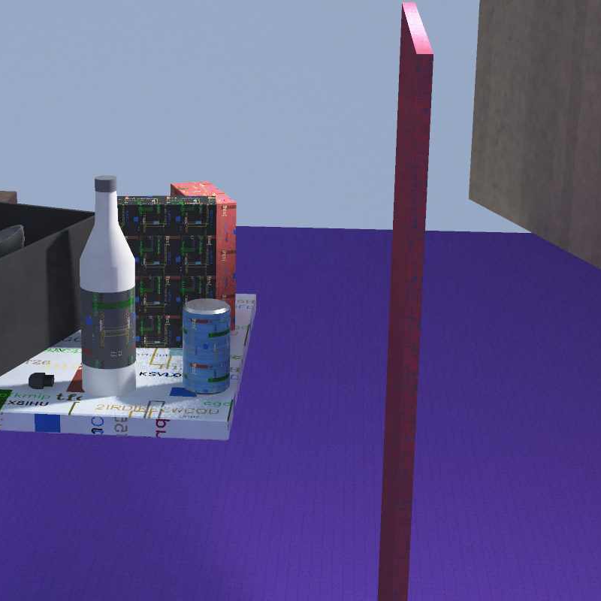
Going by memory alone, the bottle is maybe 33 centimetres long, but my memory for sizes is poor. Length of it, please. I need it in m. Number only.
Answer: 0.31
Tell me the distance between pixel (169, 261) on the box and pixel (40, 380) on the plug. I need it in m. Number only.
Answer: 0.28
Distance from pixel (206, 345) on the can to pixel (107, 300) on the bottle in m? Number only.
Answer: 0.15
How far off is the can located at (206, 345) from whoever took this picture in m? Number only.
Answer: 2.05
